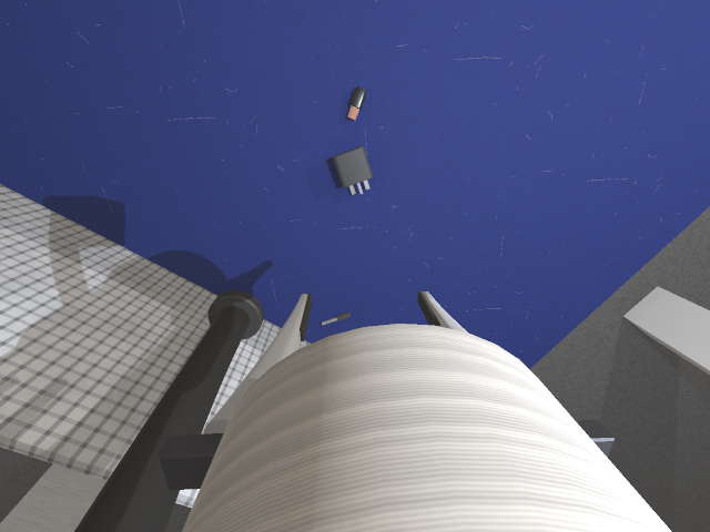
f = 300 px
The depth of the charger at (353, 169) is 414mm.
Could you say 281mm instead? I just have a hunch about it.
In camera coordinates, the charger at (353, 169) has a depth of 414mm.
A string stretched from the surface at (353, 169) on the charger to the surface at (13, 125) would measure 460mm.
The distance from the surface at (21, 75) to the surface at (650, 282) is 2057mm.
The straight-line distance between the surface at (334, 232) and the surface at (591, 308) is 495mm.
